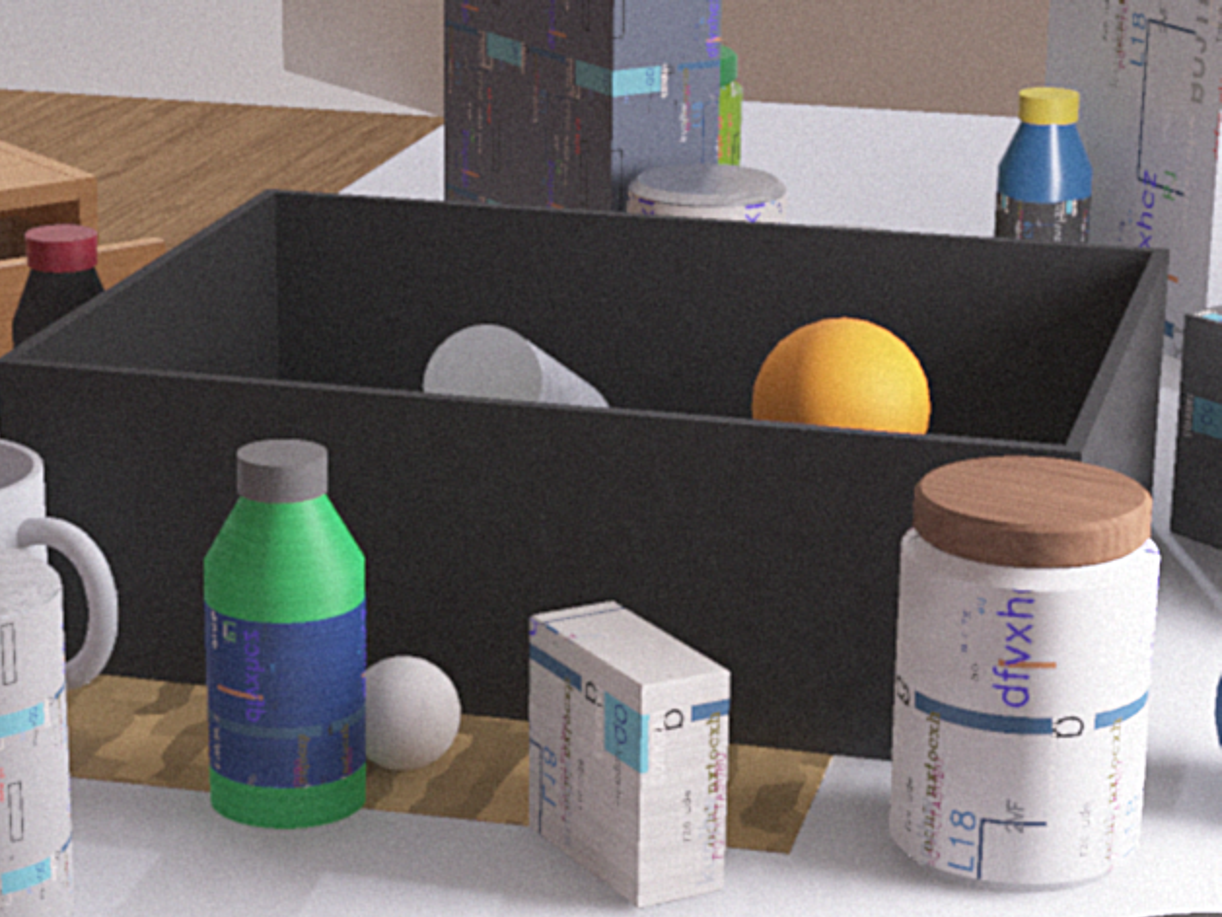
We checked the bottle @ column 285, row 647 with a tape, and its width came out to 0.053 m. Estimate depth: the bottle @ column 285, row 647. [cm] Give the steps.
True size ≈ 5.3 cm (from the question)
Edge pixels: (207, 634), (364, 634)
Size in pixels = 364 - 207 = 157 px
Focal length ≈ 3420 px
Distance from the camera = focal length * true size / size in pixels = 3420 * 5.3 / 157 = 115.5 cm
